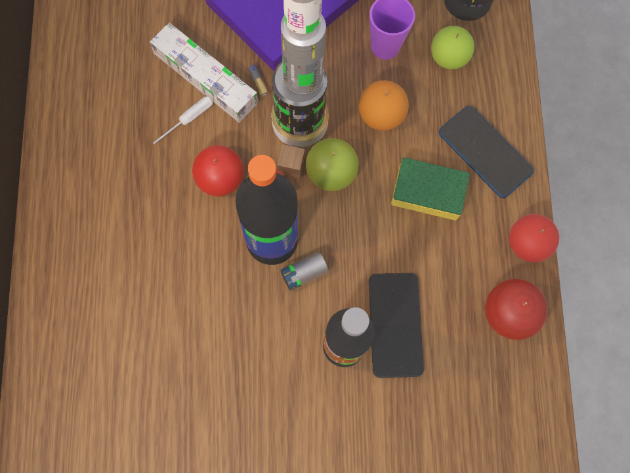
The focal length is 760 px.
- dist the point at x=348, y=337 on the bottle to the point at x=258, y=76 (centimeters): 47
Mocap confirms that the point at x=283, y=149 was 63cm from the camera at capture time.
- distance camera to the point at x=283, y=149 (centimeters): 63
